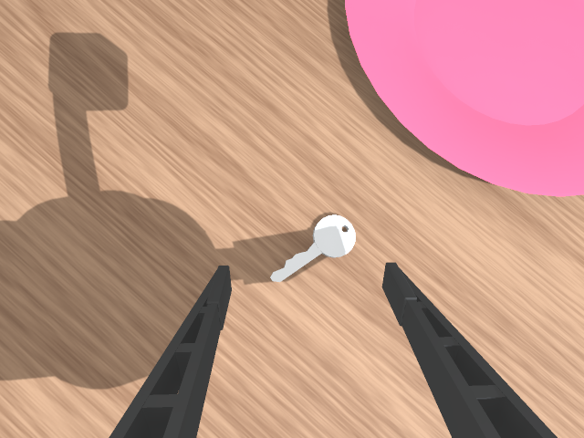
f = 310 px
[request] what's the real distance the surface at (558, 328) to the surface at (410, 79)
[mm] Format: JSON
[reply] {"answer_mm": 173}
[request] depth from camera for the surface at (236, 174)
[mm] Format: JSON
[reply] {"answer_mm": 177}
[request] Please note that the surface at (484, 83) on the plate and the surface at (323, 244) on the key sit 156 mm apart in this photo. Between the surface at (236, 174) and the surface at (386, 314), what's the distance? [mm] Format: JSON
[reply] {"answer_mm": 116}
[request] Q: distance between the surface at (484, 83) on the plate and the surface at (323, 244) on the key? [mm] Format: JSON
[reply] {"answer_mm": 156}
